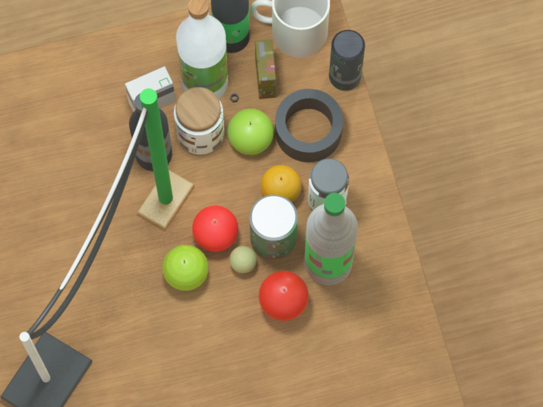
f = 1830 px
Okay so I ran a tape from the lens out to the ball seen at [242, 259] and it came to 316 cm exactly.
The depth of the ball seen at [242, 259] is 316 cm.
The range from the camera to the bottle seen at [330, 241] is 298 cm.
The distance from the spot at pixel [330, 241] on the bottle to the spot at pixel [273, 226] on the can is 15 cm.
